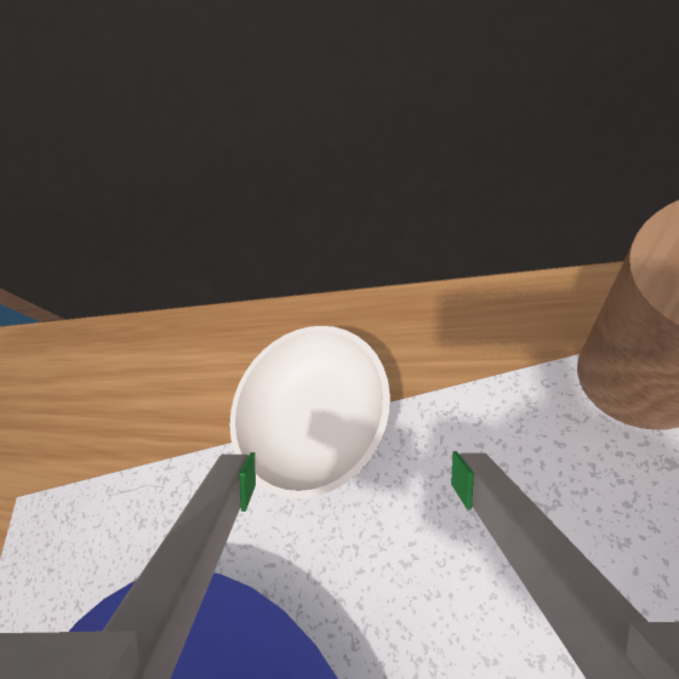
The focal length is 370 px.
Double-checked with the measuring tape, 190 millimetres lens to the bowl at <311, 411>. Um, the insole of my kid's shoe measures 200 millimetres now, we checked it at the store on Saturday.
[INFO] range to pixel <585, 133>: 372 millimetres
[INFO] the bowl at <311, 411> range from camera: 190 millimetres
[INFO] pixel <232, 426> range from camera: 183 millimetres
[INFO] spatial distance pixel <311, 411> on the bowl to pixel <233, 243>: 478 millimetres
